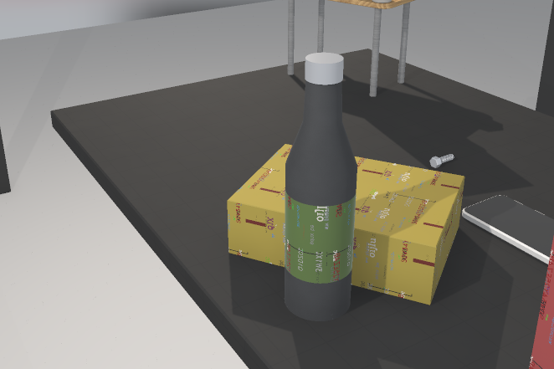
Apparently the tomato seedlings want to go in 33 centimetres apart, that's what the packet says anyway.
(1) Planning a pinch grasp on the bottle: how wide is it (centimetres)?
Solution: 5.7 centimetres
